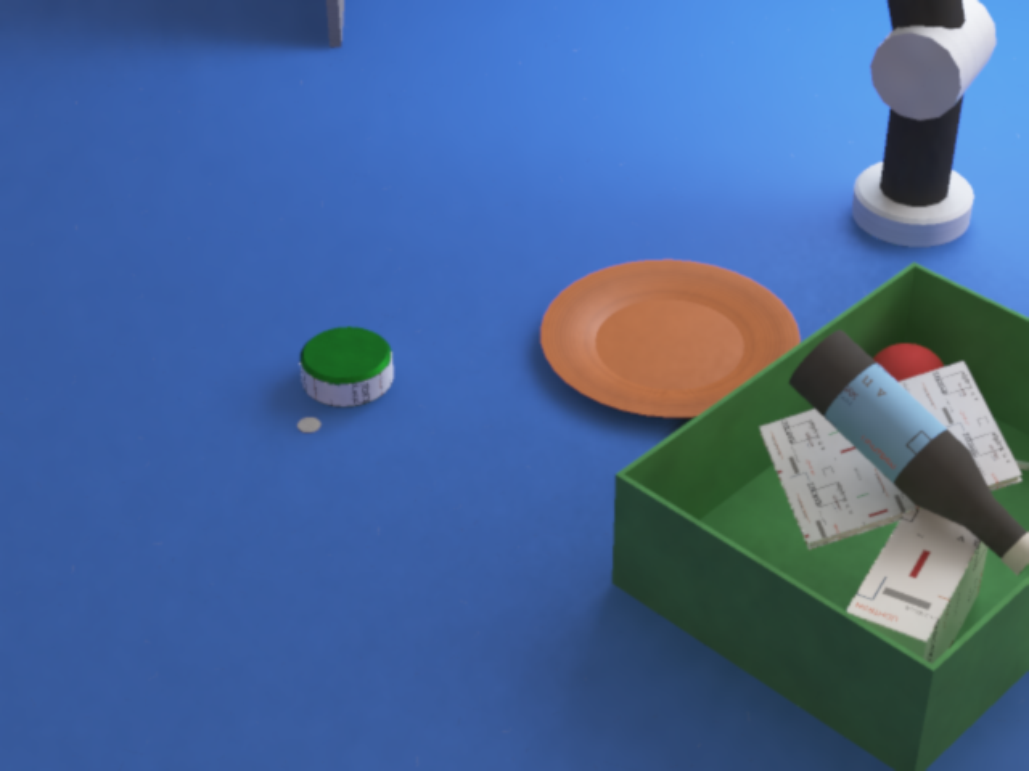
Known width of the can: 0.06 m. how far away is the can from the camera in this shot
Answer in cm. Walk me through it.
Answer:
Real size ≈ 6.0 cm (your figure)
Endpoints: (302, 370), (391, 363)
Size in the image = sqrt((391 - 302)^2 + (370 - 363)^2) = 89 px
Focal length ≈ 1950 px
Depth = focal length * real size / size in the image = 1950 * 6.0 / 89 = 131.5 cm
